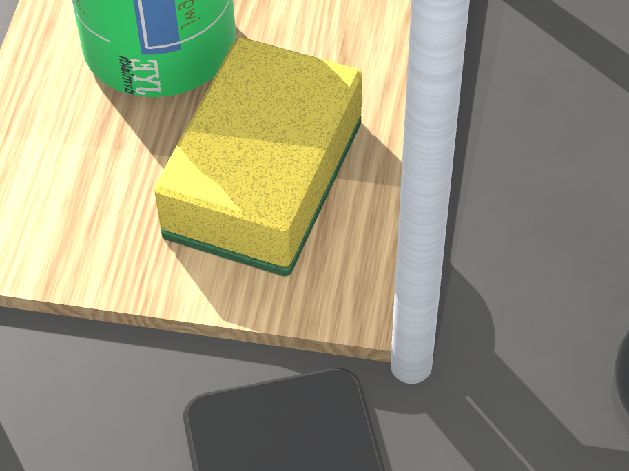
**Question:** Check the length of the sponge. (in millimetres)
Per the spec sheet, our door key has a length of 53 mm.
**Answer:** 95 mm end to end.

